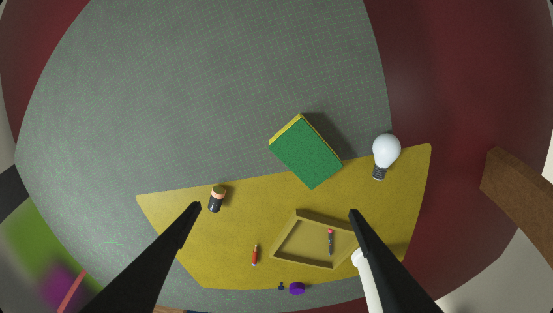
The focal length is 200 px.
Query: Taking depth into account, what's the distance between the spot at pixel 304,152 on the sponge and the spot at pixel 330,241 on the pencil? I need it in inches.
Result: 10
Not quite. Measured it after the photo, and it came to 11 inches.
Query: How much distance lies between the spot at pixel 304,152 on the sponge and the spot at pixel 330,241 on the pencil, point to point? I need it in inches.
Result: 11
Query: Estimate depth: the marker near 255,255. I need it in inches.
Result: 19
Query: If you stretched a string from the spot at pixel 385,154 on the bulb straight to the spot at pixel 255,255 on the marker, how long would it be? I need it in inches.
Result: 16
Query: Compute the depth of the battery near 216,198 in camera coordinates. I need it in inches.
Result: 15
